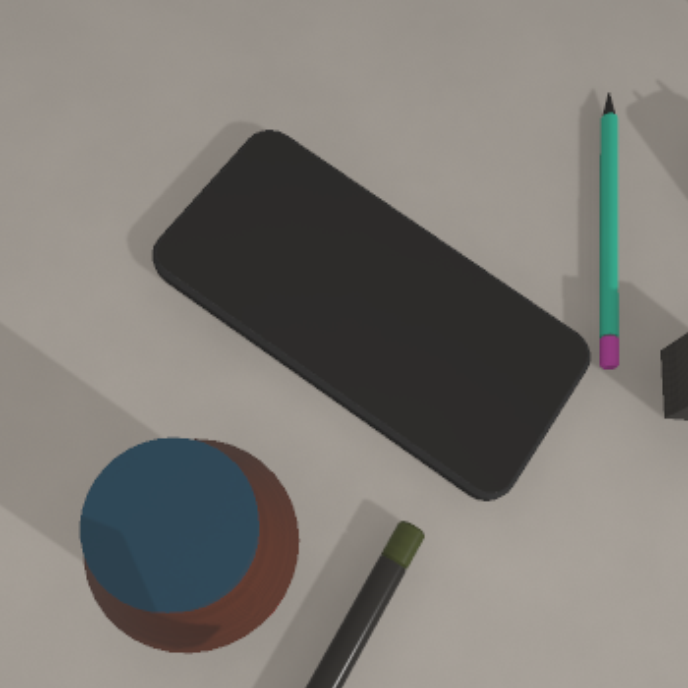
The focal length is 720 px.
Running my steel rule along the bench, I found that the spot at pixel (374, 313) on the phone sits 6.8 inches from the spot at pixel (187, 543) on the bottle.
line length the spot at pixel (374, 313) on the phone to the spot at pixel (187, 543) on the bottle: 6.8 inches
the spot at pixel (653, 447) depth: 11.6 inches
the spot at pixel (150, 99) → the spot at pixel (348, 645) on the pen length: 9.7 inches
